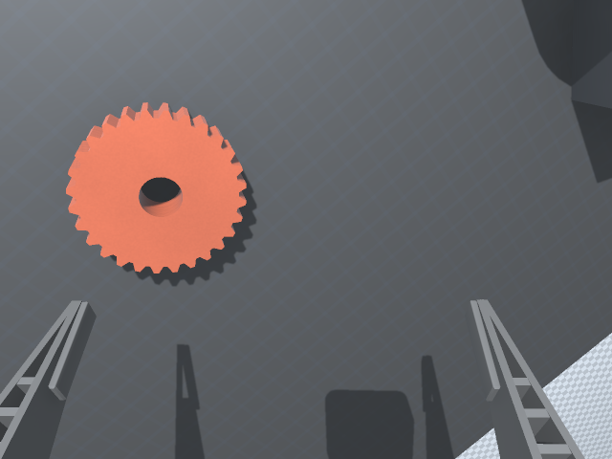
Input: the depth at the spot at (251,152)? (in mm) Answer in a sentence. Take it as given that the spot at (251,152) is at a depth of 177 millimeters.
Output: You said it's 177 millimeters.
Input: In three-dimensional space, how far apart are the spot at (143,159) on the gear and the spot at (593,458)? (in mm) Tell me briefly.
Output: 2011 millimeters
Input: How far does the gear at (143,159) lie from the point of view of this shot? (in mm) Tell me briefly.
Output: 154 millimeters.
